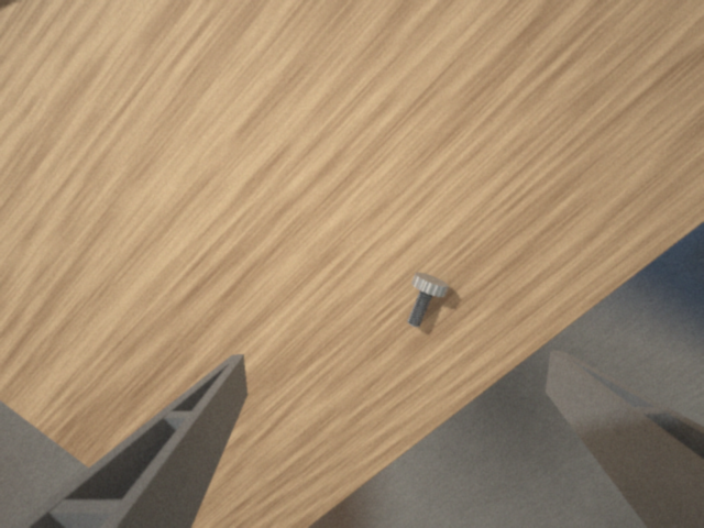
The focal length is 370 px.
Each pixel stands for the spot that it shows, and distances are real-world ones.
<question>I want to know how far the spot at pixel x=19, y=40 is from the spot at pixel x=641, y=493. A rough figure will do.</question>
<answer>Close to 30 cm.</answer>
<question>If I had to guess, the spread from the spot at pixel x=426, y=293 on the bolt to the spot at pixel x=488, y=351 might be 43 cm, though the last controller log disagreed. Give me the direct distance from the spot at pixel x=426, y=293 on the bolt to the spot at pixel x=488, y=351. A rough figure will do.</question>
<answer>6 cm</answer>
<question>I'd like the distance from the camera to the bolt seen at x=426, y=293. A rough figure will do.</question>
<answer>It's about 20 cm away.</answer>
